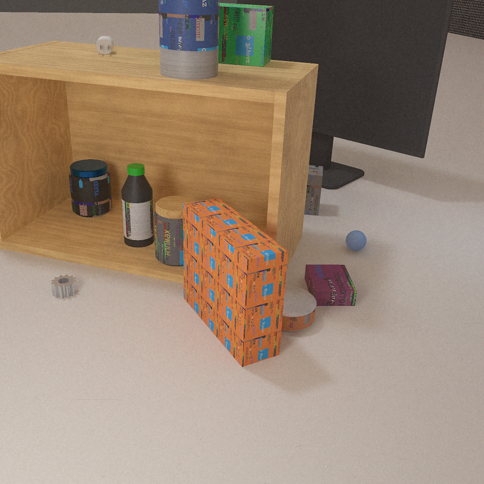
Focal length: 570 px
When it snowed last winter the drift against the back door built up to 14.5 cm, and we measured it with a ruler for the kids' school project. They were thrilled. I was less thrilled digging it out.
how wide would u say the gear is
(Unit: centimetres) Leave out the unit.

3.8

